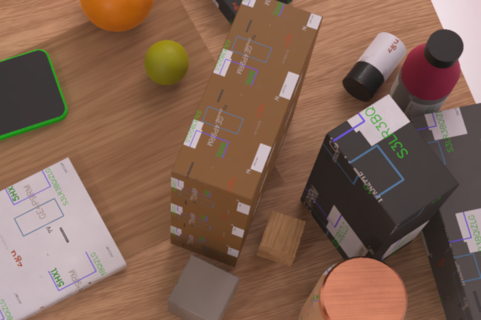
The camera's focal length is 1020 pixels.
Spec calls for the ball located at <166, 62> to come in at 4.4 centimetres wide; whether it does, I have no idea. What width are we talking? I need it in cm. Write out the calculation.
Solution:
Depth: about 96.0 cm
Edges: (145, 62), (188, 62)
Span in the image = 188 - 145 = 43 px
Actual span = depth * span in the image / focal length = 96.0 * 43 / 1020 = 4.0 cm
